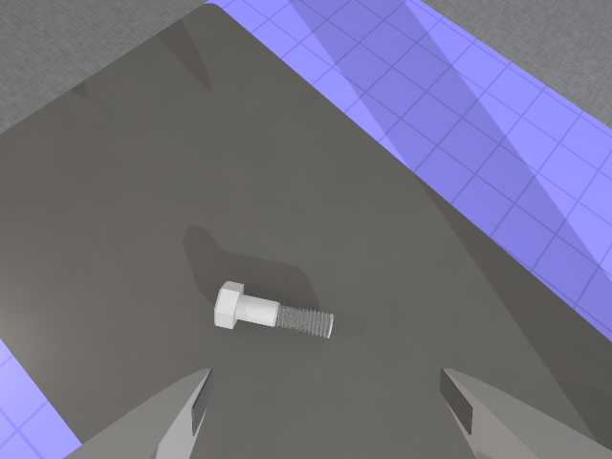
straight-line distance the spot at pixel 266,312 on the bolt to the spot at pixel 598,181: 0.283 meters
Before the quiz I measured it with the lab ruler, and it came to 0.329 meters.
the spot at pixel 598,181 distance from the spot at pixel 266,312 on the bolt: 0.329 meters
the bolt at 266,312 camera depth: 0.269 meters
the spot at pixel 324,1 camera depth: 0.399 meters
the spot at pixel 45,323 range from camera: 0.278 meters
